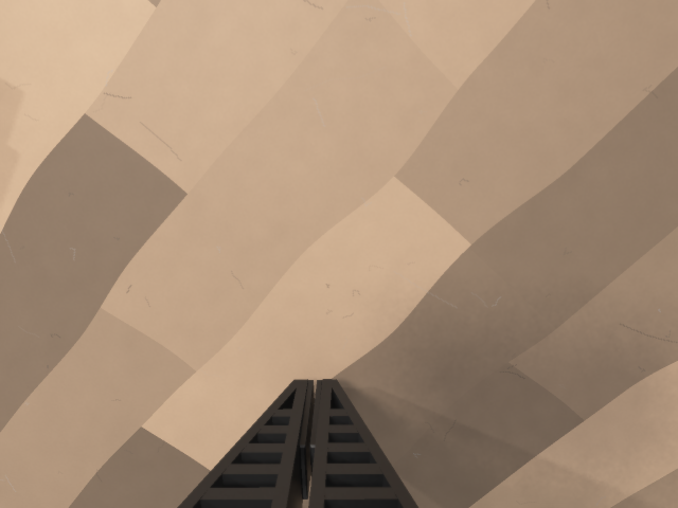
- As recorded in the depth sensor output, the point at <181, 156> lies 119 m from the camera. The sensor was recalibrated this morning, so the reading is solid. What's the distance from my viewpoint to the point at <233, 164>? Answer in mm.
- 119 millimetres or so.
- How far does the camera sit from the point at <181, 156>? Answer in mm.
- 119 m can't be right. It looks like about 119 millimetres.
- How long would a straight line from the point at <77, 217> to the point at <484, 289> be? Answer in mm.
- About 114 millimetres.
